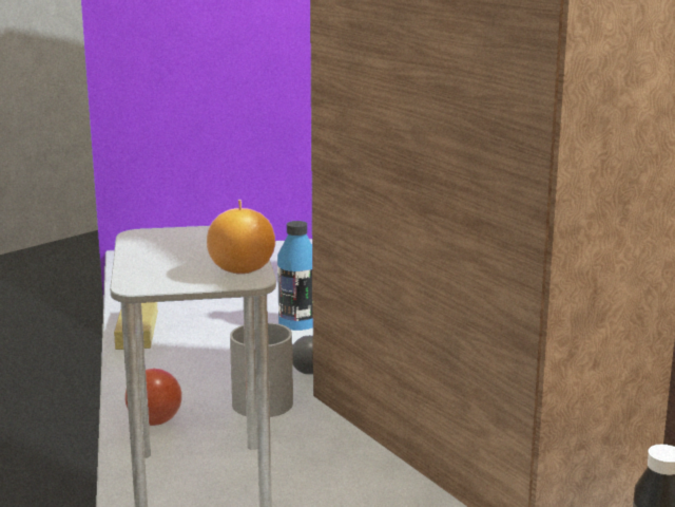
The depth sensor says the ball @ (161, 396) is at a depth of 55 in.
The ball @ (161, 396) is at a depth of 55 in.
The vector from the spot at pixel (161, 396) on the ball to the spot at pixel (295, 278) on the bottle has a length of 14.9 in.
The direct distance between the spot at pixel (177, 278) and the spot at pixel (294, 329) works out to 24.7 in.
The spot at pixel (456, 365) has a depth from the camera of 47.9 in.
